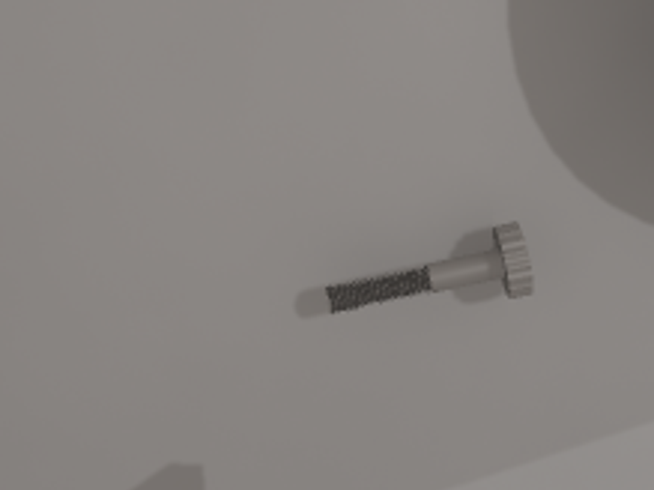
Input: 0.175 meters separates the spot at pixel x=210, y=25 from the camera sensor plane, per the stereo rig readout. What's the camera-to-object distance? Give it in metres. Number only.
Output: 0.175
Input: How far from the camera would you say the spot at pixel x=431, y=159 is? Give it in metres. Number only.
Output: 0.181
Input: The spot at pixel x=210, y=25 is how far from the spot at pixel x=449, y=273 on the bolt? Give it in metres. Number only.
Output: 0.065
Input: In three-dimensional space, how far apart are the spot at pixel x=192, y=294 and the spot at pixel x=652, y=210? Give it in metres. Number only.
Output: 0.093
